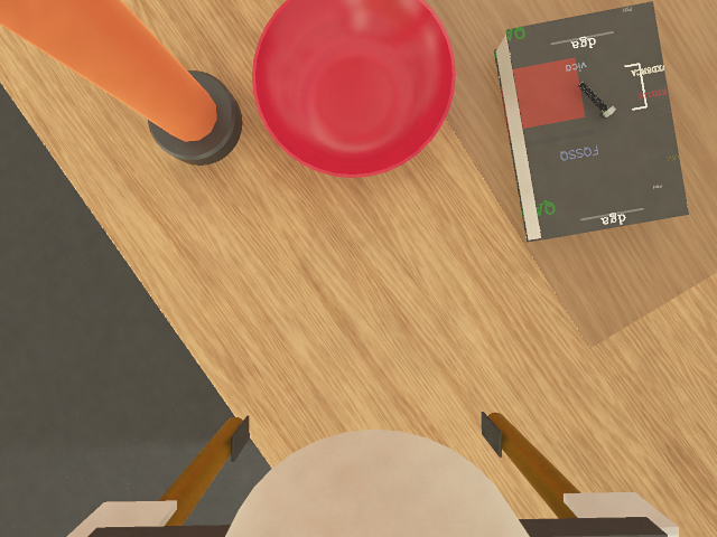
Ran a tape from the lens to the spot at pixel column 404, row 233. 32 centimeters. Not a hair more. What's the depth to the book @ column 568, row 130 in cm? 28.7 centimeters.
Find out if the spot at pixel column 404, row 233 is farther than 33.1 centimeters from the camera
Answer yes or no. No.
